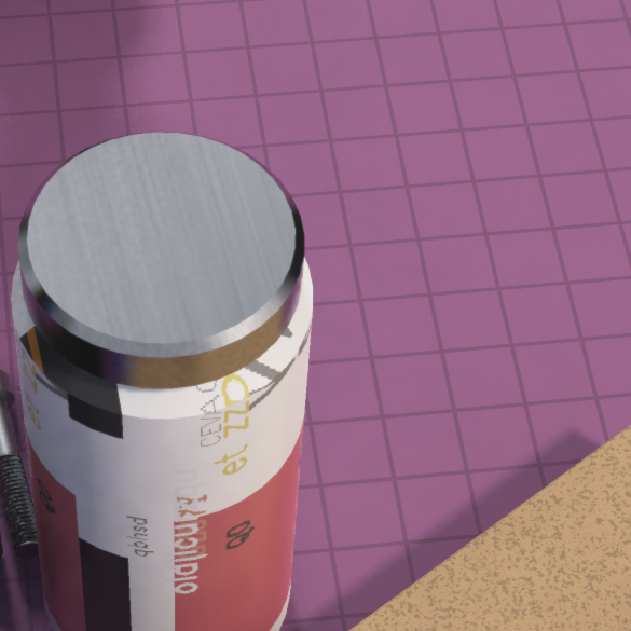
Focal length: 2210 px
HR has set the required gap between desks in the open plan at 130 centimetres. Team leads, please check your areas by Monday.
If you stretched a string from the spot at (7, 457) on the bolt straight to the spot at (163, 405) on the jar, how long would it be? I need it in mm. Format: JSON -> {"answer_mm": 146}
